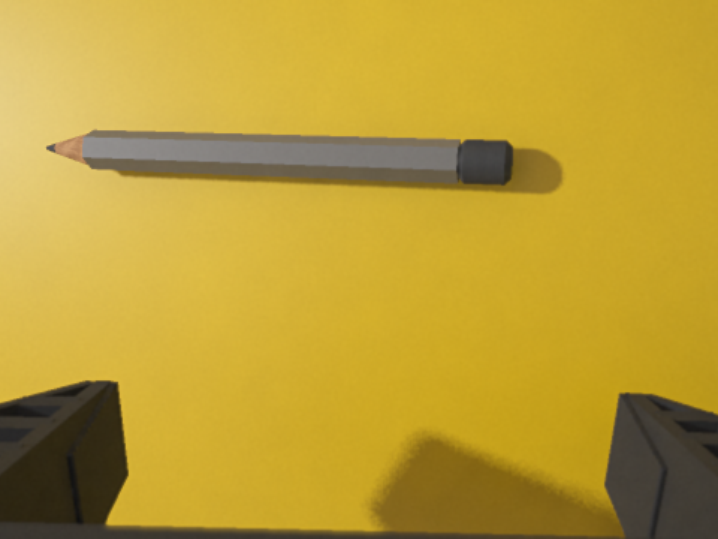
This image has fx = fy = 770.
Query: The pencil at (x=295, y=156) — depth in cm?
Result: 13.4 centimeters
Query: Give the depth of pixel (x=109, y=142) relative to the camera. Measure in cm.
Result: 14.2 centimeters
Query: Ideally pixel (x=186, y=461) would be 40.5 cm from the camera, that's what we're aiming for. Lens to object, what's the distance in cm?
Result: 14.7 centimeters
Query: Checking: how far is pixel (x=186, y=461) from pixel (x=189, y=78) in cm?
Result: 7.2 centimeters
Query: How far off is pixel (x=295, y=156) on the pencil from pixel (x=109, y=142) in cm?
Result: 3.6 centimeters
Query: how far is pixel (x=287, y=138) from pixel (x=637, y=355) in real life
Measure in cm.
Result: 7 centimeters
